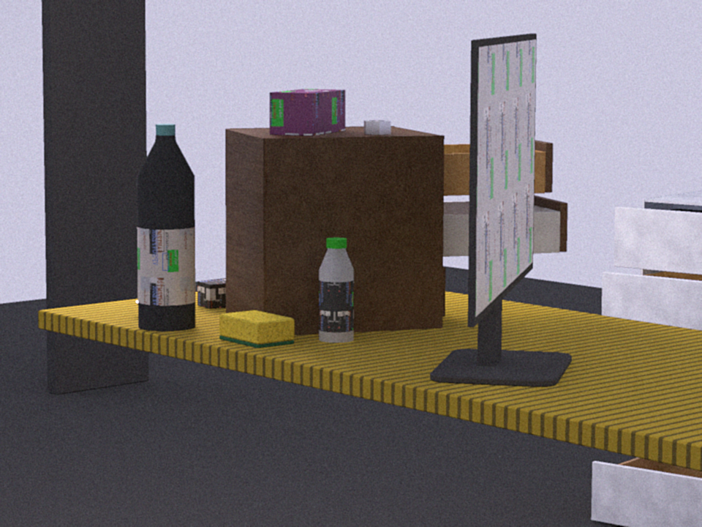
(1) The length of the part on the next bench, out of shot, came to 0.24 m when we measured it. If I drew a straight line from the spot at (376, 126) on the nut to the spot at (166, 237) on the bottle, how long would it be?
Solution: 0.36 m
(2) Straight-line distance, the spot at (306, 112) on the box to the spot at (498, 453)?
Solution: 2.55 m
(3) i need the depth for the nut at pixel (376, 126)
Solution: 3.09 m
